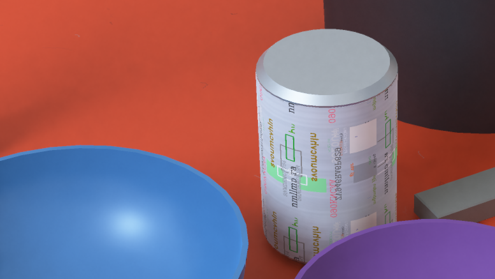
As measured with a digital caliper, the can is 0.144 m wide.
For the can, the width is 0.144 m.
